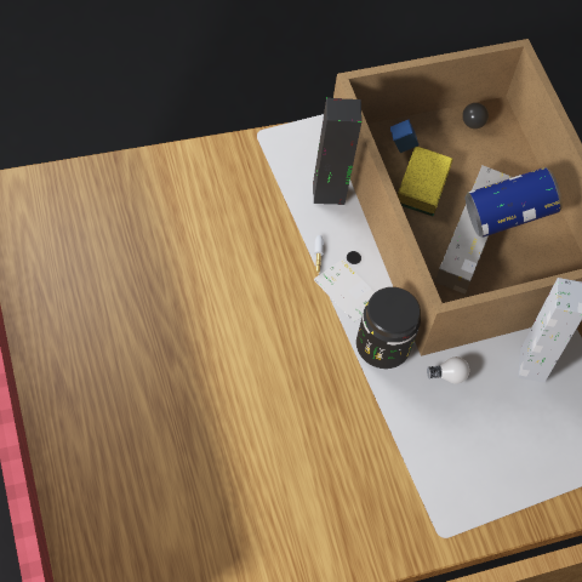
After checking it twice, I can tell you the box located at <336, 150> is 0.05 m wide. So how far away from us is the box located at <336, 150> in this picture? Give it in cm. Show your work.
True size = 5.0 cm (your figure)
Endpoints: (319, 148), (354, 154)
Apparent size = sqrt((354 - 319)^2 + (154 - 148)^2) = 36 px
Focal length: about 1220 px
Distance = focal length * true size / apparent size = 1220 * 5.0 / 36 = 169.4 cm
